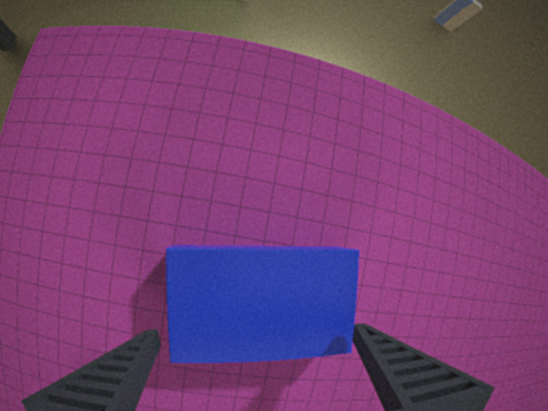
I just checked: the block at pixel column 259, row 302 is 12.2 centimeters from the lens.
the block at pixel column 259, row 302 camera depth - 12.2 centimeters.
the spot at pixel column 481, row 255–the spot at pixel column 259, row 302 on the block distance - 17.4 centimeters.
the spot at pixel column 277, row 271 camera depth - 12.5 centimeters.
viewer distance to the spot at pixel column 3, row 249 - 11.9 centimeters.
